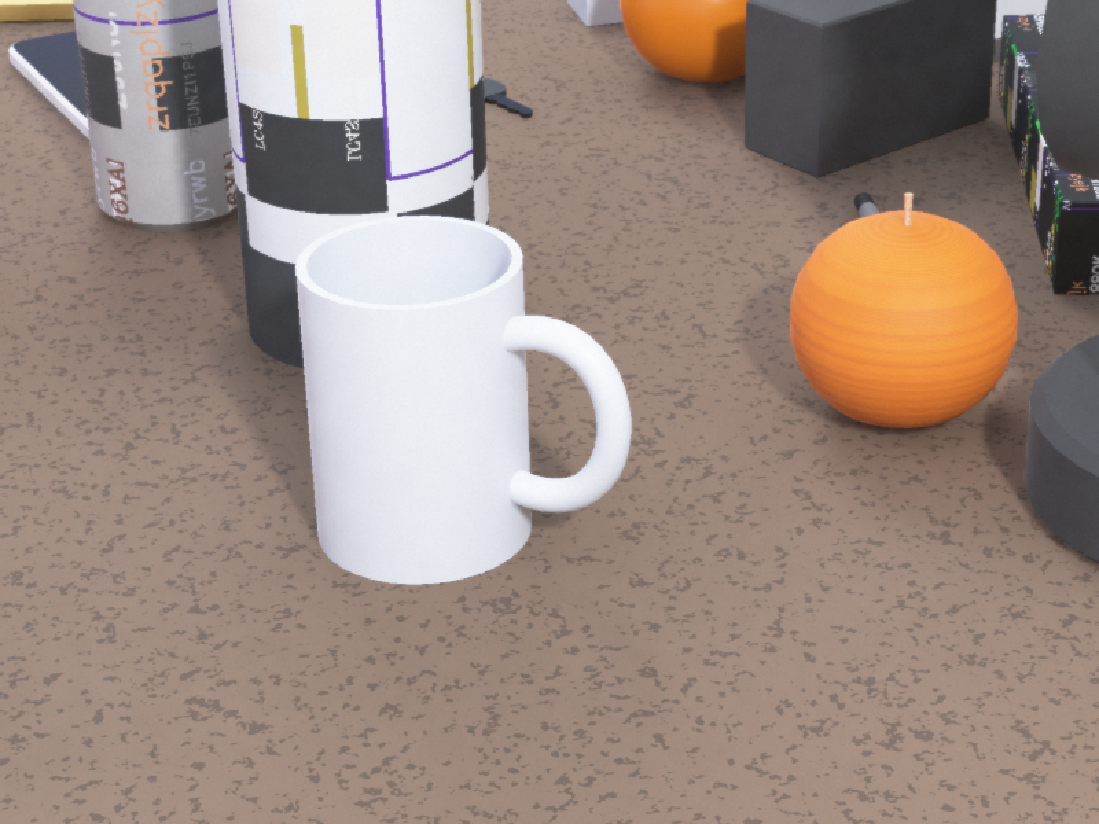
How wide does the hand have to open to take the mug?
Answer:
3.6 inches.
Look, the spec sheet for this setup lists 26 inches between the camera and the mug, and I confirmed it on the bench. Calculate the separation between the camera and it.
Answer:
26 inches.
